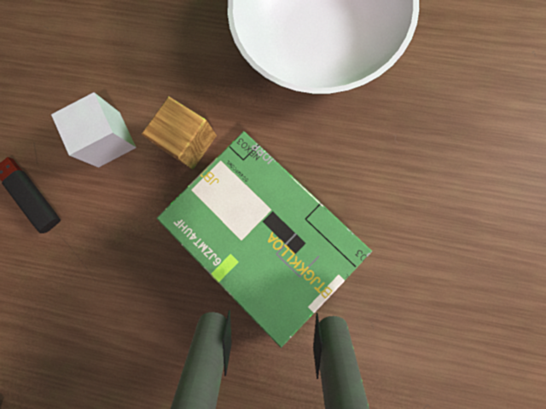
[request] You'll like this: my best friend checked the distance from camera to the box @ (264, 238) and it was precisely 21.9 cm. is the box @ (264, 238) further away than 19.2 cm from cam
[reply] Yes
